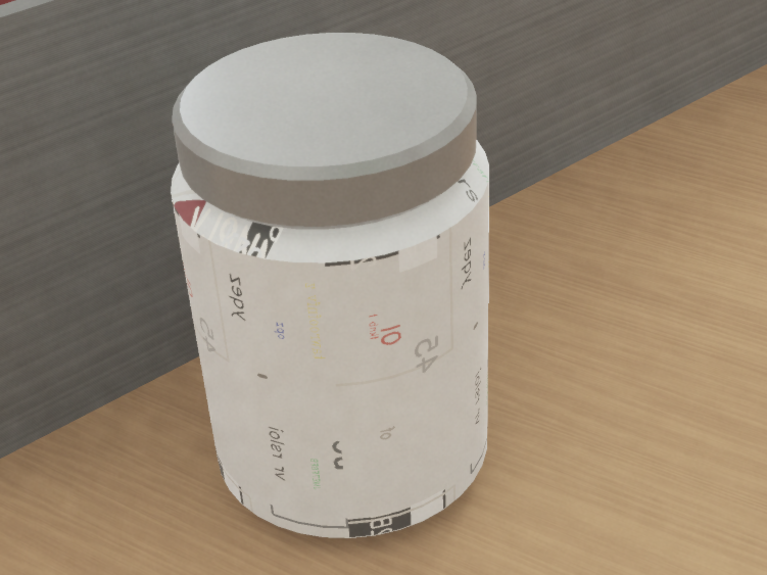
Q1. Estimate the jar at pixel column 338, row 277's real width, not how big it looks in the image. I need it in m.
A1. 0.069 m.

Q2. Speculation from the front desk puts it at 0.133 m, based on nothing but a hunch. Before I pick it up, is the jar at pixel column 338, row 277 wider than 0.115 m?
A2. No.

